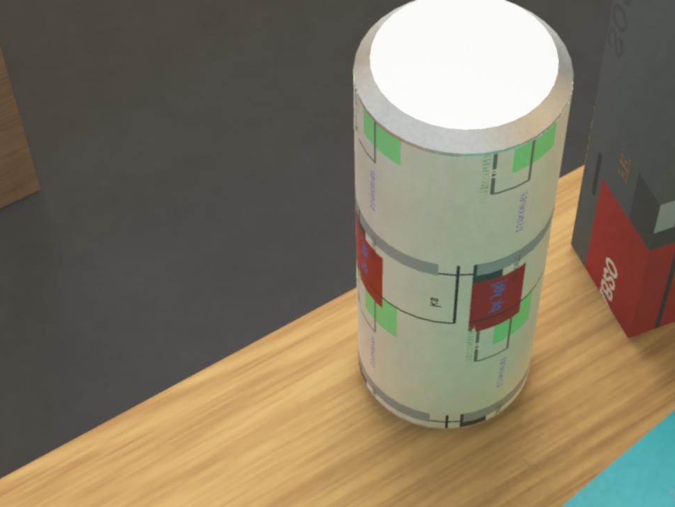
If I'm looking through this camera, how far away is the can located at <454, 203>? approximately 35.9 centimeters
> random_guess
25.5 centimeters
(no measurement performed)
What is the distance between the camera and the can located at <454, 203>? approximately 35.9 centimeters
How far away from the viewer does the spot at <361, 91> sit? approximately 35.5 centimeters
